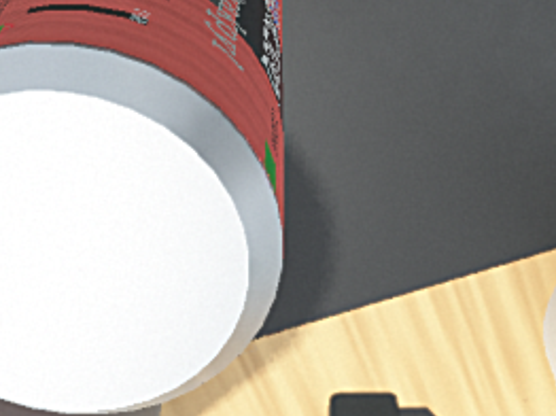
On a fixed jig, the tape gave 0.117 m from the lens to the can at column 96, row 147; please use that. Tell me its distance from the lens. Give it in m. 0.117 m.
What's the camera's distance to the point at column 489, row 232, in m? 0.279 m.
